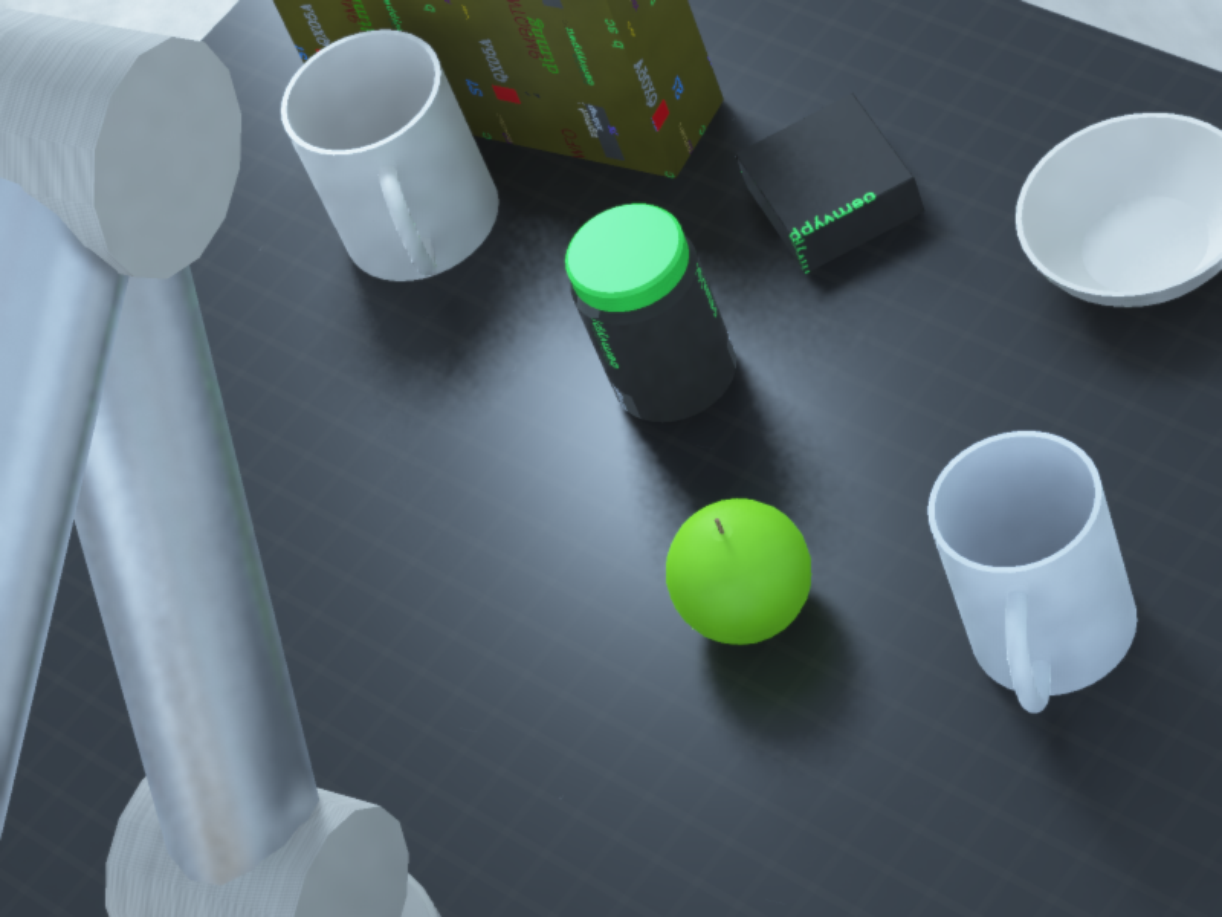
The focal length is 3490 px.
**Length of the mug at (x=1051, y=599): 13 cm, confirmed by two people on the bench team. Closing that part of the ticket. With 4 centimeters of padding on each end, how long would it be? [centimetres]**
It works out to 21 centimeters.

